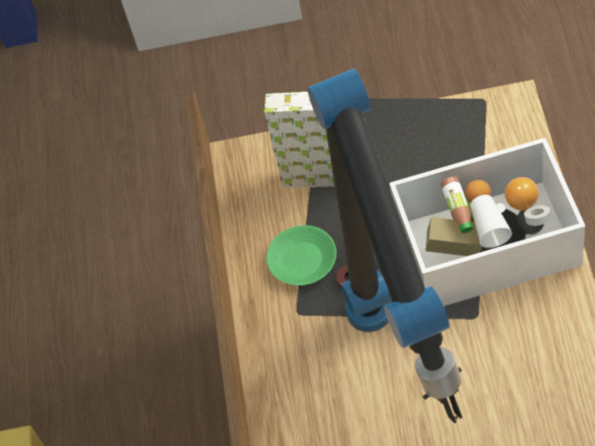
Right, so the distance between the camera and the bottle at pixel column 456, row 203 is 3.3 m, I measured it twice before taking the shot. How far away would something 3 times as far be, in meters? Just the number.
9.9

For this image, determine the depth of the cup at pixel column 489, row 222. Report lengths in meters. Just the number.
3.25

